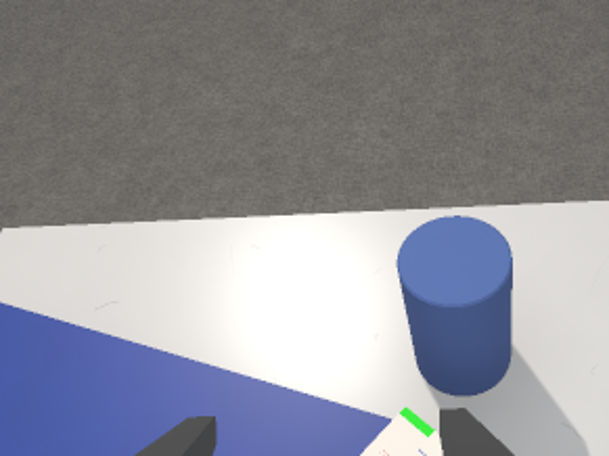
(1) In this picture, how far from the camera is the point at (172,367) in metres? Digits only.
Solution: 0.306
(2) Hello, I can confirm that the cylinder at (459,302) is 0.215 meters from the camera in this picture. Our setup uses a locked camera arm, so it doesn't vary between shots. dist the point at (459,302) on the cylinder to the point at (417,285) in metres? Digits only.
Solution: 0.016
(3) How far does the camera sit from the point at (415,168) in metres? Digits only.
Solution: 1.346
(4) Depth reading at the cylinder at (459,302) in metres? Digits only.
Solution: 0.215
